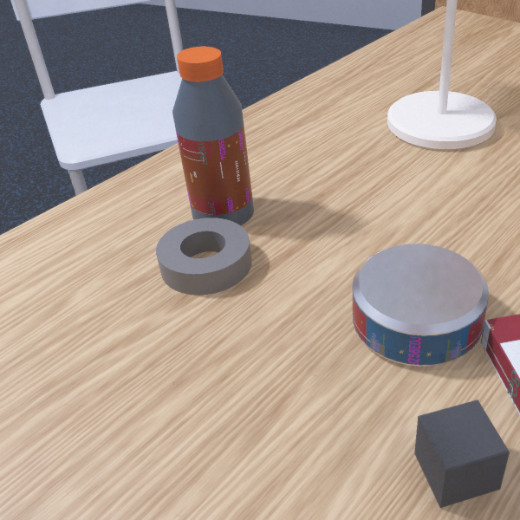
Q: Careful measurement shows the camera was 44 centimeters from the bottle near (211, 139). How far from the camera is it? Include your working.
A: Distance ≈ 44.0 cm (from the question)
So the depth is 44.0 cm.
